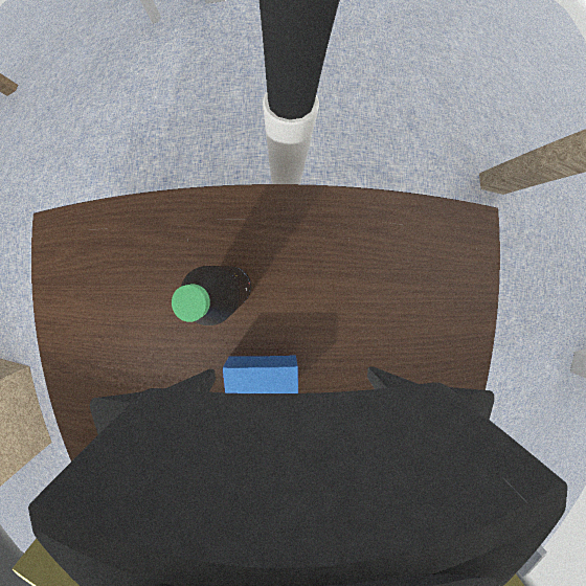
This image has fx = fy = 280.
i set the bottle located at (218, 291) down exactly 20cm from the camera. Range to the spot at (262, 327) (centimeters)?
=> 33.8 cm
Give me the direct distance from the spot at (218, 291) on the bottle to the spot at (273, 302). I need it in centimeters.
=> 14 cm
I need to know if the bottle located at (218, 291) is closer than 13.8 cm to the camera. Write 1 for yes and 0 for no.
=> 0
